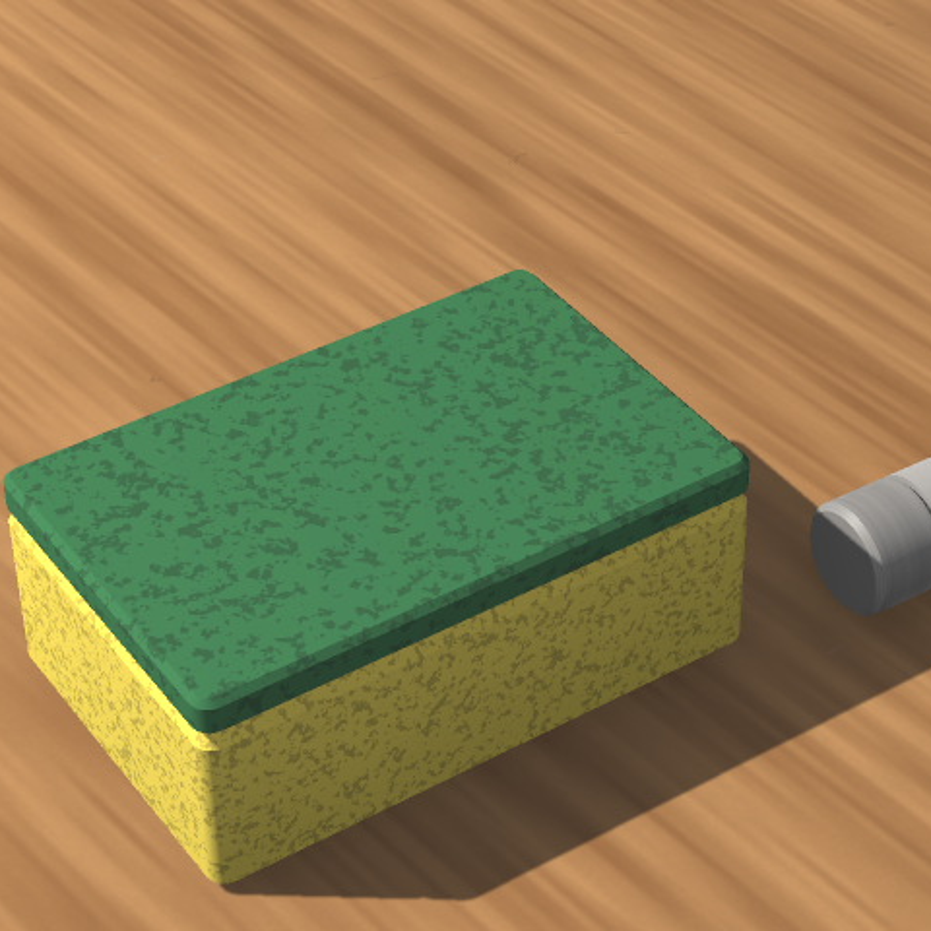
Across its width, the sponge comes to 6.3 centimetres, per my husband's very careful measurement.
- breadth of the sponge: 6.3 centimetres.
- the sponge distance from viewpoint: 37.4 centimetres.
